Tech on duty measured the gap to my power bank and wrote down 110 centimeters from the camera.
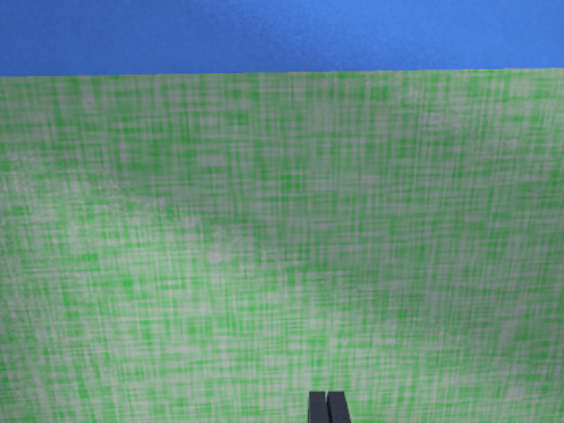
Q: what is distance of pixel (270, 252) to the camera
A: 21.5 centimeters.
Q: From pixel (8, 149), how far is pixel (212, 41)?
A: 9.7 centimeters.
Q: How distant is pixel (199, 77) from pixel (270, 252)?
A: 8.2 centimeters.
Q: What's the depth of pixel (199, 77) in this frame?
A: 19.4 centimeters.
